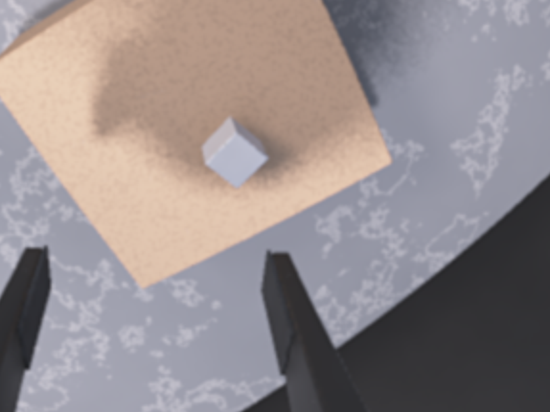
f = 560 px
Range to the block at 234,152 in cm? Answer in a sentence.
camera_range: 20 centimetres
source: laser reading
The depth is 20 centimetres.
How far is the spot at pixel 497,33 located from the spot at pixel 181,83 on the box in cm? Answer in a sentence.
It comes to 18.4 centimetres.
